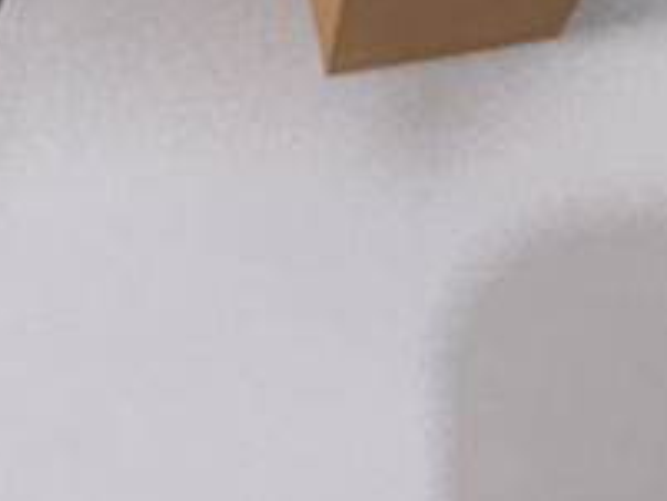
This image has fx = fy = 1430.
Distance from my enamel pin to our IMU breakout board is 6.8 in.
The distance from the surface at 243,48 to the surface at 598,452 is 3.6 in.
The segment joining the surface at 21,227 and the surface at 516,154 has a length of 3.3 in.
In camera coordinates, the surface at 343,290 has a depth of 9.6 in.
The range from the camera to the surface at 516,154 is 10 in.
